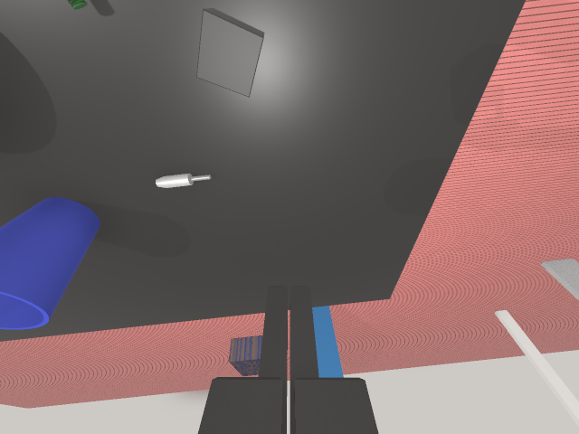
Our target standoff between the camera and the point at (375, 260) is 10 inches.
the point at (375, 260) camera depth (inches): 13
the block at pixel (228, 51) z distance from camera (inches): 5
